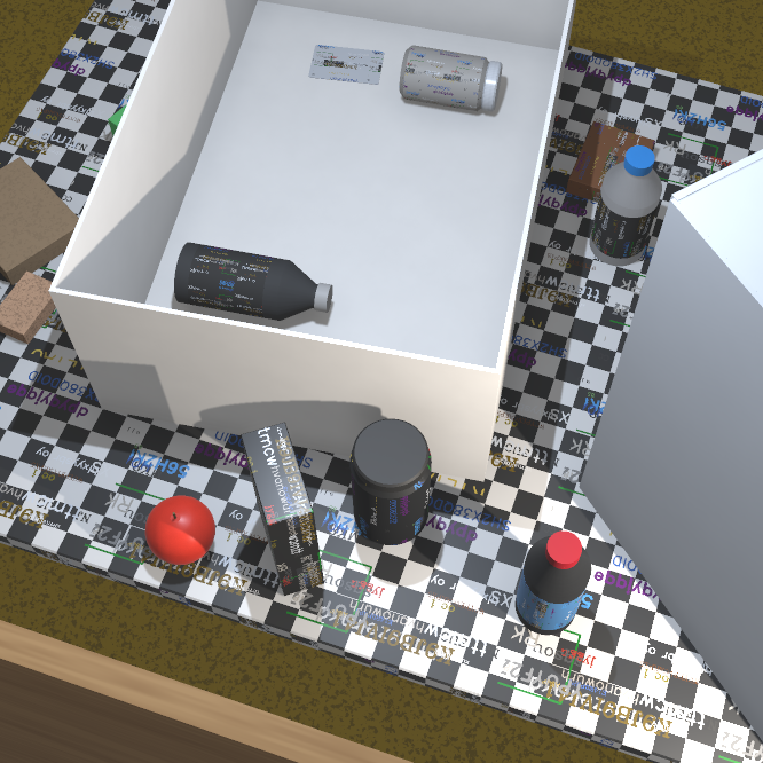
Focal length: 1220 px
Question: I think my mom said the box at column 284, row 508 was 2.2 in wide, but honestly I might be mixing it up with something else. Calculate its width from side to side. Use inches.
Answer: 1.6 in

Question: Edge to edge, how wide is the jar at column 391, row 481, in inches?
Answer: 2.8 in

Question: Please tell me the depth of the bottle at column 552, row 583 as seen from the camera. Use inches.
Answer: 41.5 in

